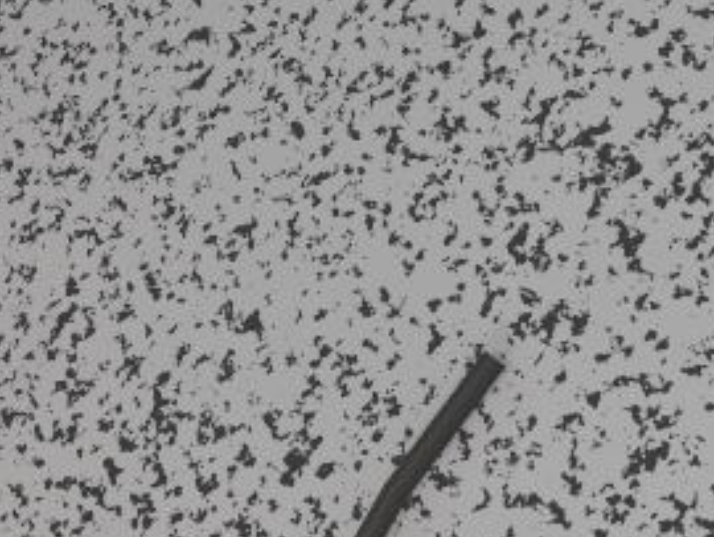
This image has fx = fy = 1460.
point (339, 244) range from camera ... 31.7 centimeters.
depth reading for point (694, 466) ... 26.8 centimeters.
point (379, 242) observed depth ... 31.3 centimeters.
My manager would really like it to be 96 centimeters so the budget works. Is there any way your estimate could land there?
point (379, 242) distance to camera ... 31.3 centimeters.
